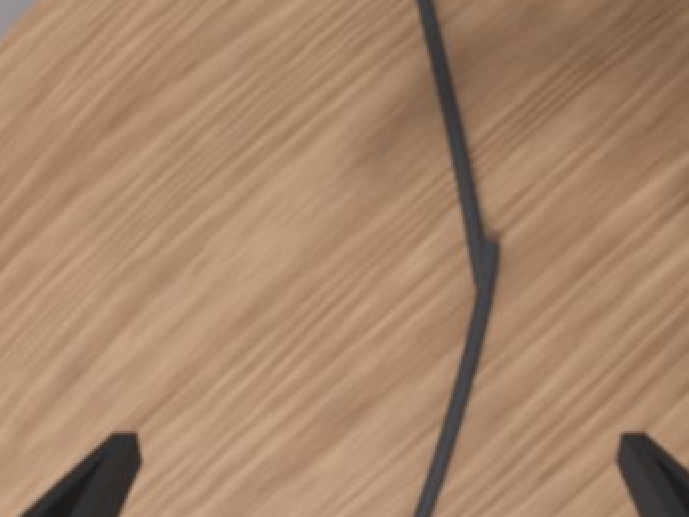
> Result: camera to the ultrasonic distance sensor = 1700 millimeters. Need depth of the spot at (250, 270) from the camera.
~219 millimeters
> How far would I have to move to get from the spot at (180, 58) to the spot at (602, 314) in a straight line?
~154 millimeters
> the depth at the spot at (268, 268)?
~219 millimeters
